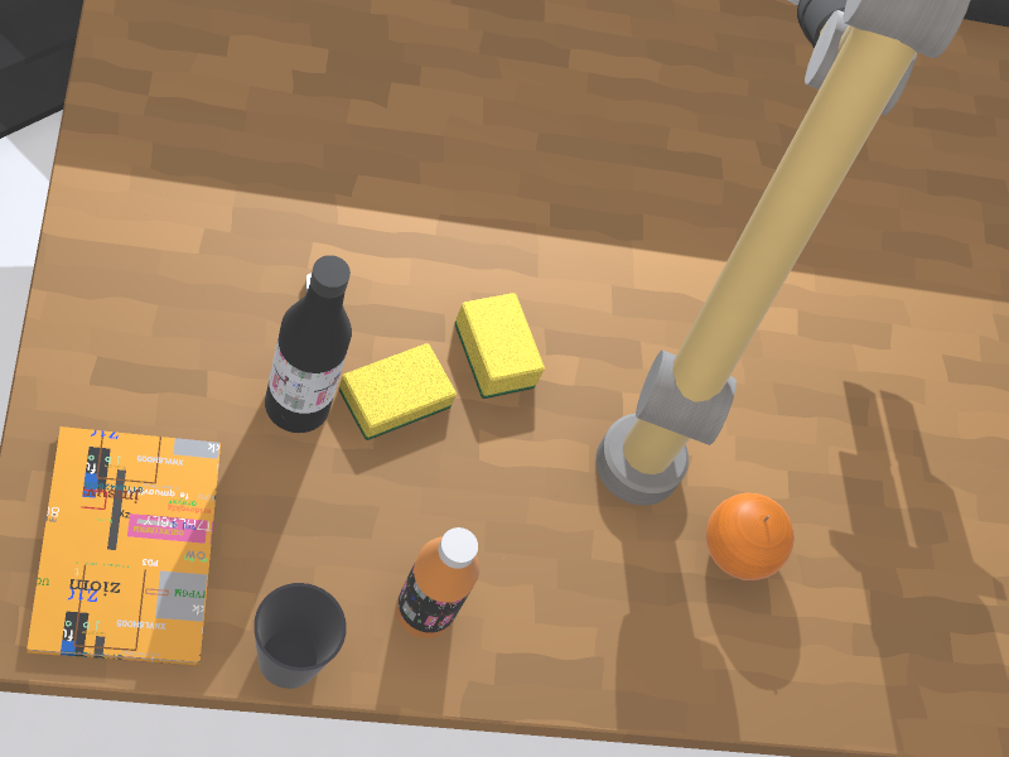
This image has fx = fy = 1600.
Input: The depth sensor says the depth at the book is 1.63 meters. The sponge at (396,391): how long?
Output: 0.11 meters
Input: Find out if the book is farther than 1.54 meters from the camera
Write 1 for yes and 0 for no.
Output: 1
